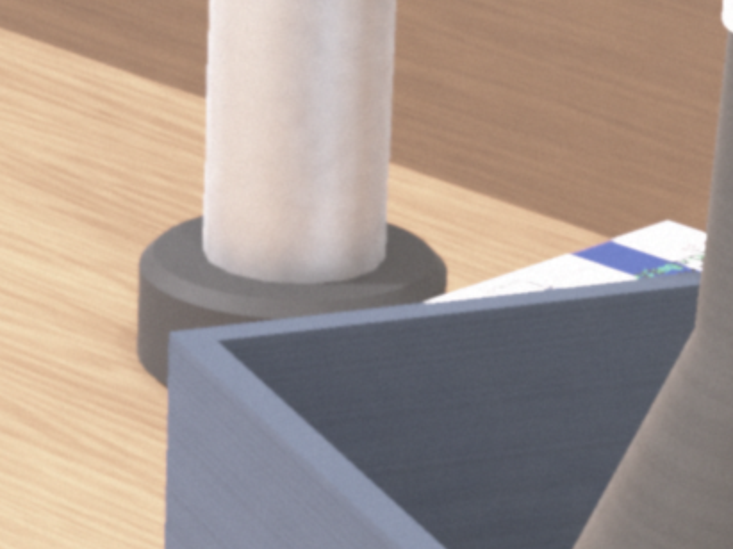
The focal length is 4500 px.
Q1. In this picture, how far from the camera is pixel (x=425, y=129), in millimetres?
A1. 3853mm.

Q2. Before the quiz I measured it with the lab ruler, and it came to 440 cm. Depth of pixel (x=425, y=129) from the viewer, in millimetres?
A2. 4400mm.

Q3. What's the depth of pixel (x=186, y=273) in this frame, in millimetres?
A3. 1429mm.

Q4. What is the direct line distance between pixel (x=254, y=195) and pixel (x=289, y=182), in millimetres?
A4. 13mm.

